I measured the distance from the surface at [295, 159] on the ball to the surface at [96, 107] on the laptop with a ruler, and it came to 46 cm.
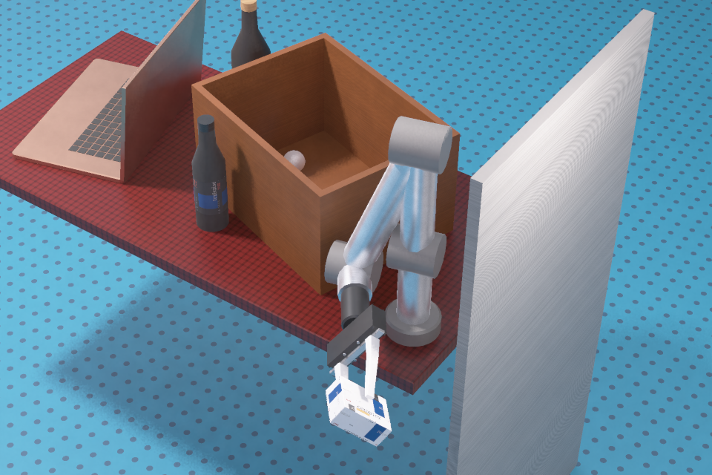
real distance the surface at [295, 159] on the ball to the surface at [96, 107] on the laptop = 46 cm.
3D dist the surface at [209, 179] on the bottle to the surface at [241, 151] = 8 cm.
